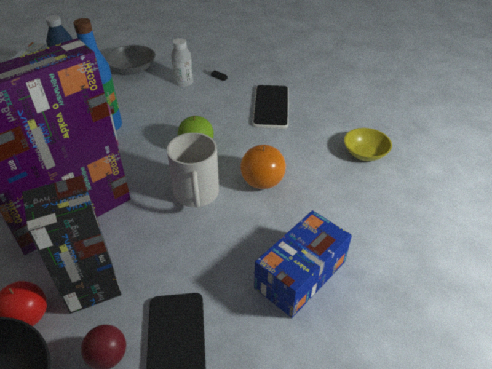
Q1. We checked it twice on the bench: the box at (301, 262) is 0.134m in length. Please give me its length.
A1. 0.134m, going by the figure you gave.

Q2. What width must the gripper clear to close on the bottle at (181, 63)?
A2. 0.039m

